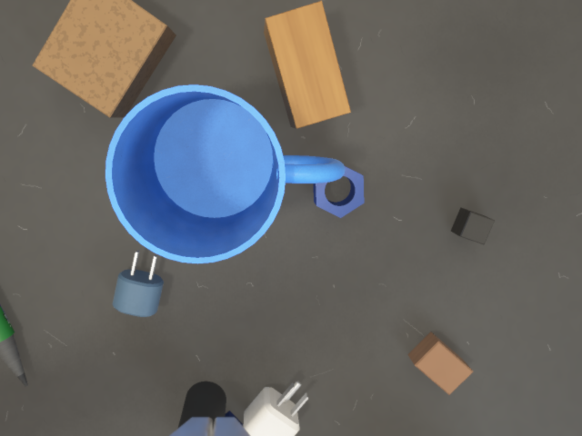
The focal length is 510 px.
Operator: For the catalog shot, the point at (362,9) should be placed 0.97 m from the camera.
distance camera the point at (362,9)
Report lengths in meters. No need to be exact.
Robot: 0.34 m
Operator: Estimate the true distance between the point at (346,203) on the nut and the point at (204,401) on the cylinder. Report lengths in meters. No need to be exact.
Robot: 0.17 m
